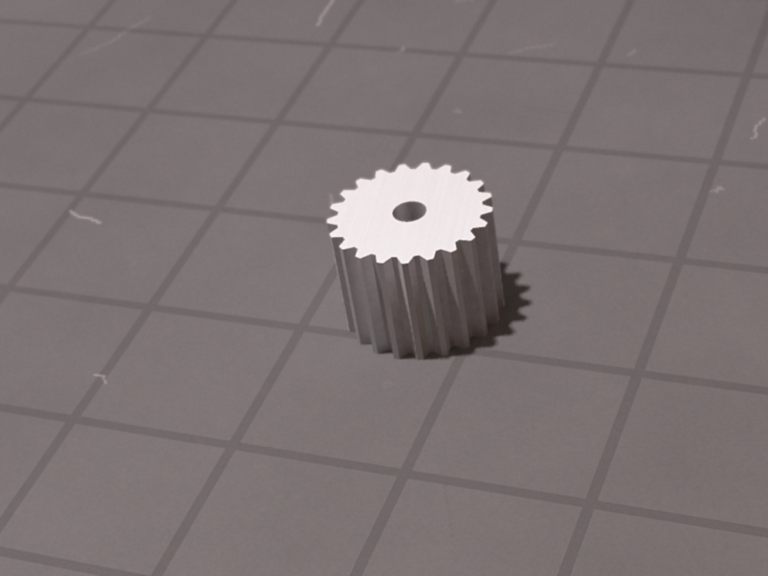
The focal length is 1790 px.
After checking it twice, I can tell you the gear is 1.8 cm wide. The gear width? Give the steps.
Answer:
Physical span: about 1.8 cm (your figure)
Answer: 1.8 cm
